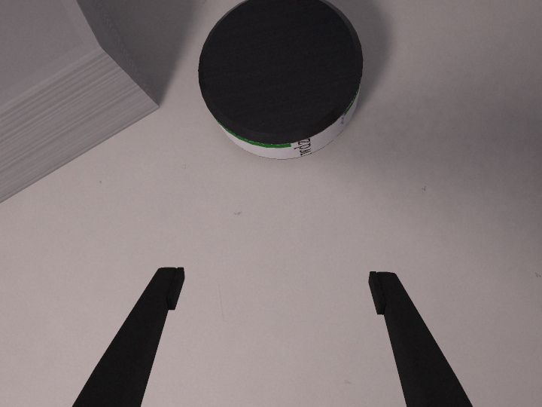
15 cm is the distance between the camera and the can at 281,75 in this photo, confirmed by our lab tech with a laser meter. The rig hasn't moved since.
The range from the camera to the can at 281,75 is 15 cm.
